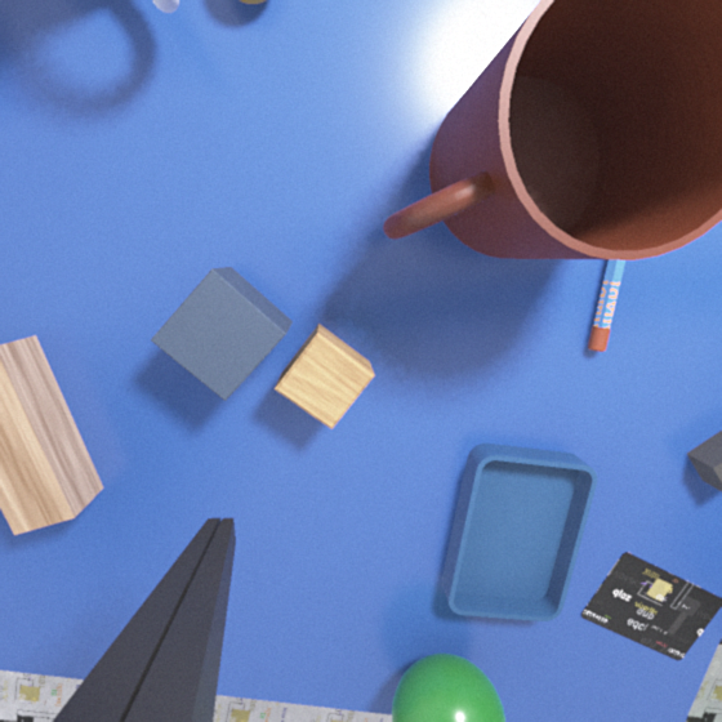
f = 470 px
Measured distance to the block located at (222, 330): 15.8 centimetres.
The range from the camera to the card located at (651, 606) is 23.3 centimetres.
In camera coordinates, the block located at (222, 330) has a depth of 15.8 centimetres.
